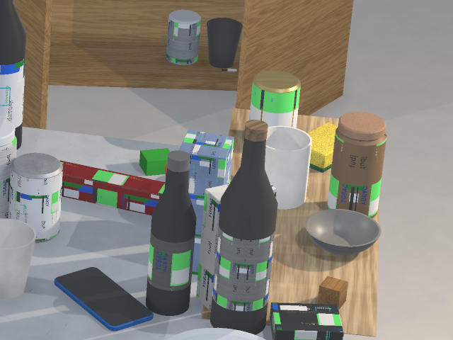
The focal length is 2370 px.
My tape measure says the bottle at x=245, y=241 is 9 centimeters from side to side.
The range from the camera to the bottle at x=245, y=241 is 380 centimeters.
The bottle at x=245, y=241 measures 9 centimeters across.
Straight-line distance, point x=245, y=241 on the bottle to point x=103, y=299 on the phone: 29 centimeters.
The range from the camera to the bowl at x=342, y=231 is 420 centimeters.
